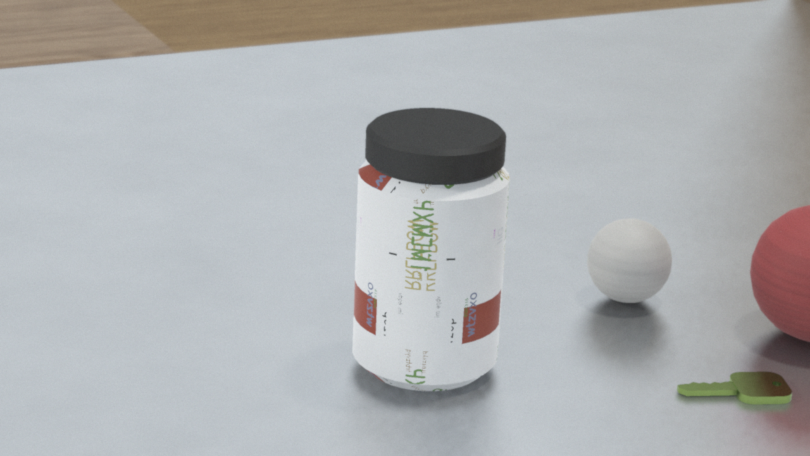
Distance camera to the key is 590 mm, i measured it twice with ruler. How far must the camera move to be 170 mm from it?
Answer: That comes to 420 mm.
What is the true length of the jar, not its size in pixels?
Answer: 98 mm.
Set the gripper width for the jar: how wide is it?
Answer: 51 mm
